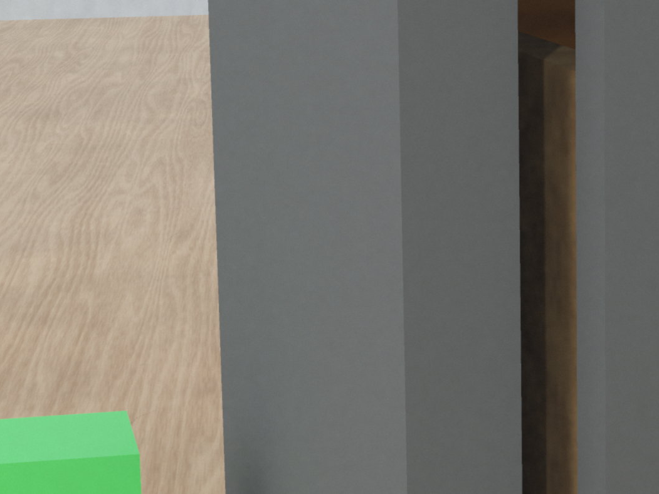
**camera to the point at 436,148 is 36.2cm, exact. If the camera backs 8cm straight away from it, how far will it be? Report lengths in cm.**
44.2cm

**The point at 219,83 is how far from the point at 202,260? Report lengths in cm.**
42.8cm

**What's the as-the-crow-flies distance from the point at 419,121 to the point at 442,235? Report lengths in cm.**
1.9cm

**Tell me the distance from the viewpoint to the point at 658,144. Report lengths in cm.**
35.4cm

